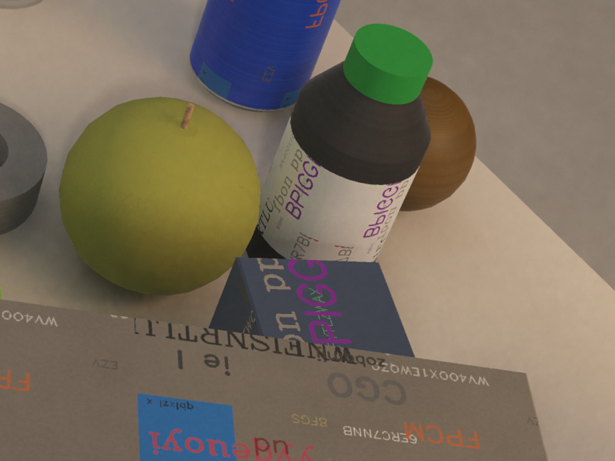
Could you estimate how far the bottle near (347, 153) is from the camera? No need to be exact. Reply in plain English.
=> Around 64 centimeters.
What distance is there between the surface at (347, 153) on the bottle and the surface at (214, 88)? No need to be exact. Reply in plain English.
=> About 13 centimeters, straight-line.
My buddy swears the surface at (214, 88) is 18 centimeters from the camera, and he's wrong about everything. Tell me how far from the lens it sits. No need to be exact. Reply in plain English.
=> Around 75 centimeters.
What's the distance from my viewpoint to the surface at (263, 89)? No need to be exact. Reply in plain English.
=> Roughly 75 centimeters from the viewpoint.
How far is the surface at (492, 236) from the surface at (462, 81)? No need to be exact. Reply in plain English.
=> Roughly 122 centimeters.
